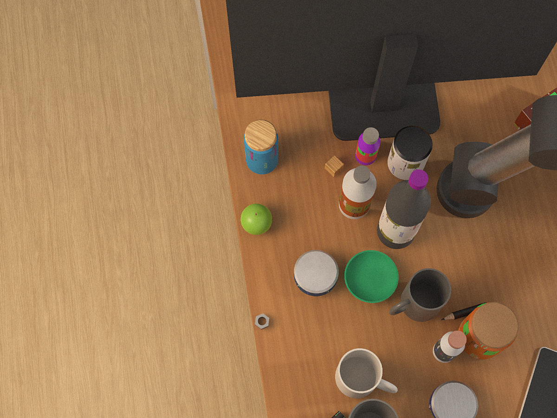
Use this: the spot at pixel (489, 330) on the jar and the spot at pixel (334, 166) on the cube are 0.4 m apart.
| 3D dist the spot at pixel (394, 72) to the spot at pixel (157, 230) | 0.9 m |
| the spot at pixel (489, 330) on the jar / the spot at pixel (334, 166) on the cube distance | 0.4 m |
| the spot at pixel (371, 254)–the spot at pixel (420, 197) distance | 0.2 m |
